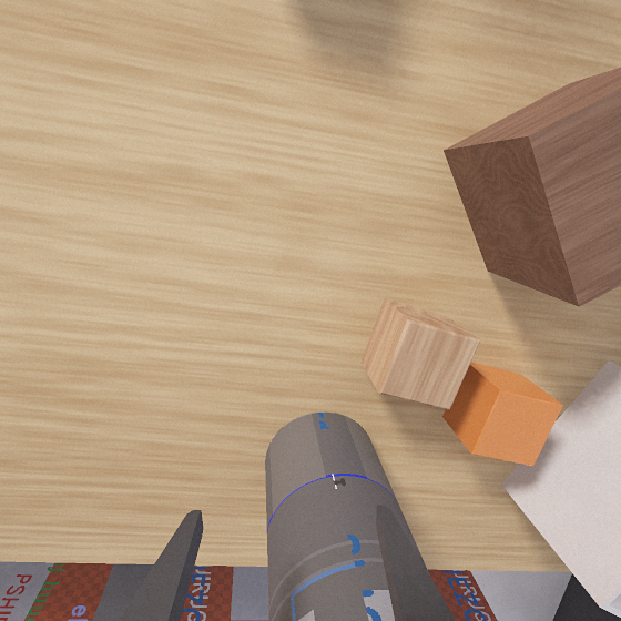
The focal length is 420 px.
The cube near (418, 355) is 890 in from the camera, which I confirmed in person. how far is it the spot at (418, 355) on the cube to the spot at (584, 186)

roughly 3 in

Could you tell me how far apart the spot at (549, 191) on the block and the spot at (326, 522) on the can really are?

roughly 5 in

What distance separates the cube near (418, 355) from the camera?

It looks closer to 6 in, so I'd double-check that 890 in.

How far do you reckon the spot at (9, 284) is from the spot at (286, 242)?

roughly 4 in

